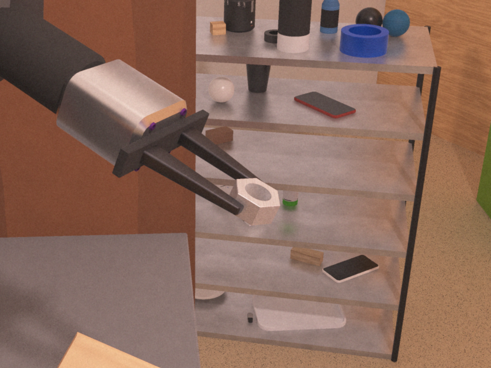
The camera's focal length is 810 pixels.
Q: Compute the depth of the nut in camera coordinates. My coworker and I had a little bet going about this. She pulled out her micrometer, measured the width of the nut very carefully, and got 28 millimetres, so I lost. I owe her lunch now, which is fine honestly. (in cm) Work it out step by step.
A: True span = 2.8 cm, as given
Opposite edges: (231, 190), (276, 213)
Span in the image = √((276 - 231)² + (213 - 190)²) = 51 px
Depth = focal length · true span / span in the image = 810 · 2.8 / 51 = 44.5 cm
